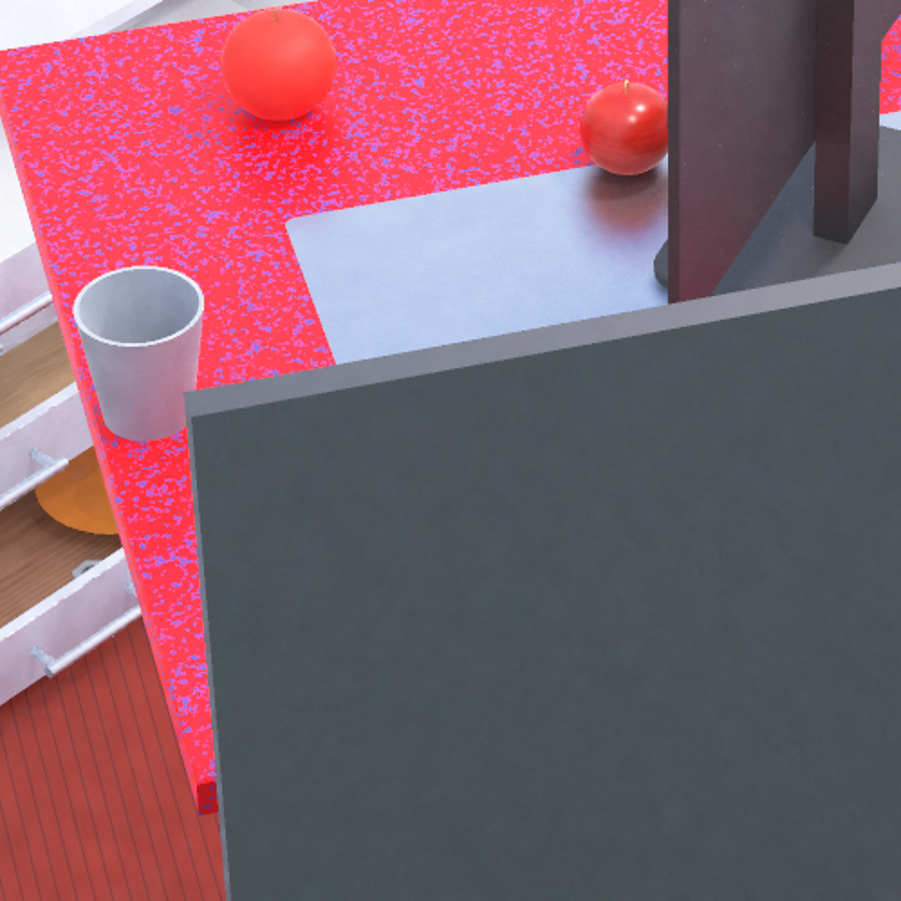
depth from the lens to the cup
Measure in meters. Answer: 2.84 metres
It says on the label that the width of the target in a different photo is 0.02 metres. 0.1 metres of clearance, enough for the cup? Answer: yep
